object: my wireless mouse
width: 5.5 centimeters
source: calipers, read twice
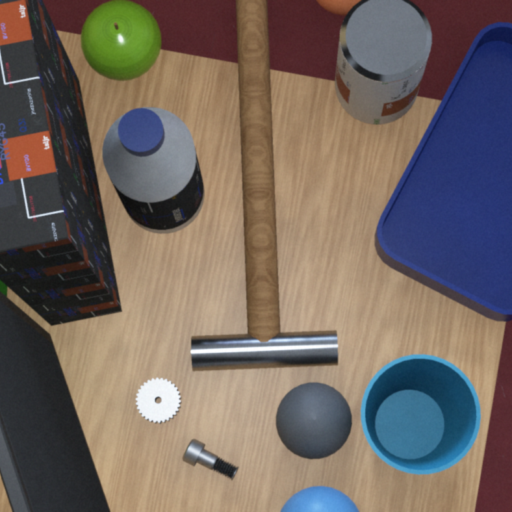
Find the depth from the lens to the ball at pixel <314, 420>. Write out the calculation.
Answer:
Actual size ≈ 5.5 cm
Opposite edges: (276, 421), (351, 421)
Size in pixels = 351 - 276 = 75 px
Focal length ≈ 1520 px
Distance = focal length × actual size / size in pixels = 1520 × 5.5 / 75 = 111.5 cm
